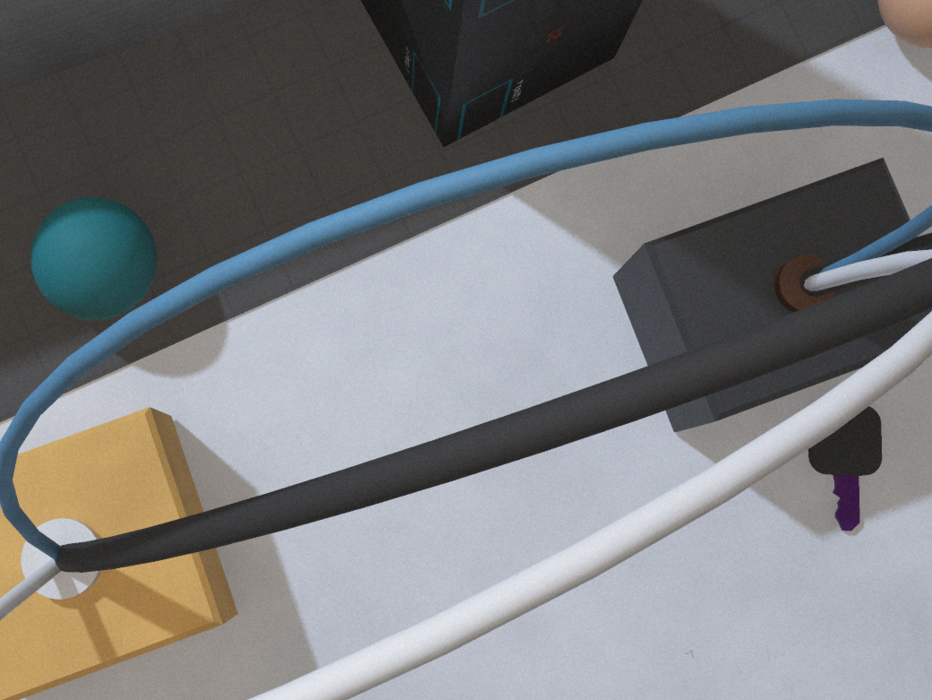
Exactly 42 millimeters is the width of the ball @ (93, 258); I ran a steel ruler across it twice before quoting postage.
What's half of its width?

21 millimeters

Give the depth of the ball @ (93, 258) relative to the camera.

400 millimeters

